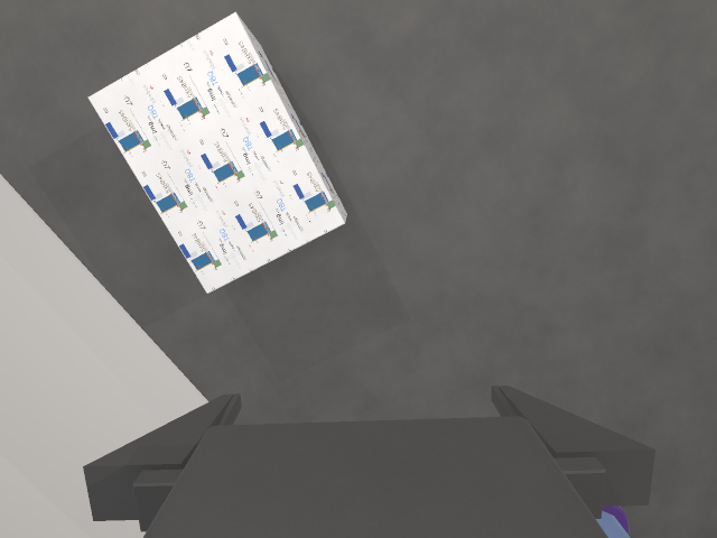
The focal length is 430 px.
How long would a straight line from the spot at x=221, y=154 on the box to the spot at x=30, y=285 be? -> 1.372 meters.
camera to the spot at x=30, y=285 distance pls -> 1.365 meters.
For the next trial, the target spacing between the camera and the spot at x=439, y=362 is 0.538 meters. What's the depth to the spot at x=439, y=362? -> 0.501 meters.
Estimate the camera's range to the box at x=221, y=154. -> 0.36 meters.
